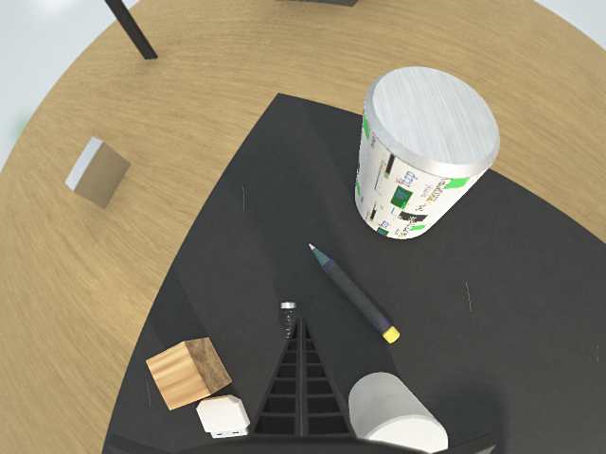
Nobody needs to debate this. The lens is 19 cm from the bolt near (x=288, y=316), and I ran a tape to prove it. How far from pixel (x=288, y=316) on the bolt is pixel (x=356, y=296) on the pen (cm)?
It comes to 5.3 centimeters.

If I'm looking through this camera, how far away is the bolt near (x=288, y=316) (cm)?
It's 19 centimeters, as stated.

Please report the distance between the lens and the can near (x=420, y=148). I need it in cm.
That's 10.3 centimeters.

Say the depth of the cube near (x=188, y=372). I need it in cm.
That's 15.1 centimeters.

